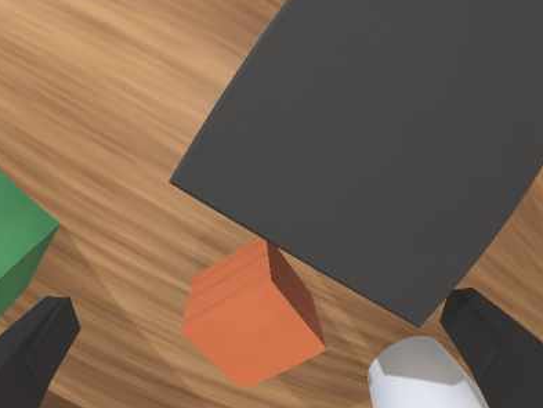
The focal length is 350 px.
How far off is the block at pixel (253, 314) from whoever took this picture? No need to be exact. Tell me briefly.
0.12 m.
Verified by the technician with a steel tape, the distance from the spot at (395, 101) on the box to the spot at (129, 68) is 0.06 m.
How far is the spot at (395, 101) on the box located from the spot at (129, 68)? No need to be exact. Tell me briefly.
It comes to 0.06 m.
